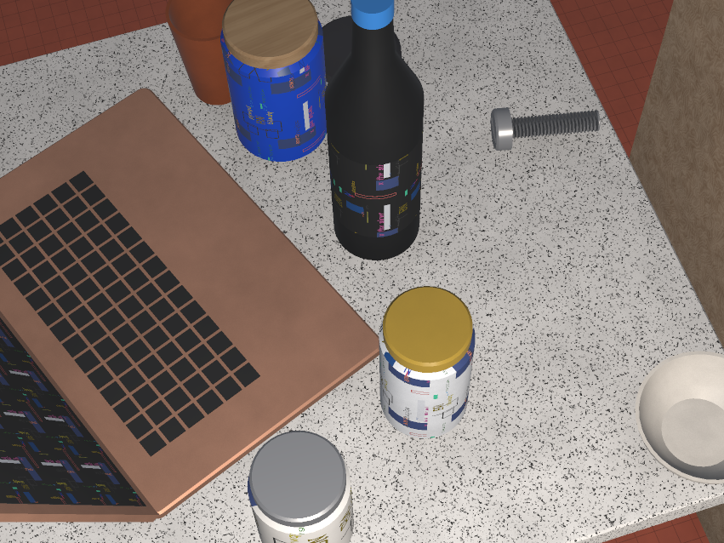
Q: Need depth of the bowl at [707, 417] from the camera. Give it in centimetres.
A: About 108.4 centimetres
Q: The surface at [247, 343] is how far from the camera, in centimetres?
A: About 111.5 centimetres
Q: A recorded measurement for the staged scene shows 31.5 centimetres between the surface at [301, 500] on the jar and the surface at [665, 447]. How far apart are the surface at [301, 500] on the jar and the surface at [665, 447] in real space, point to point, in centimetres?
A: 31.5 centimetres
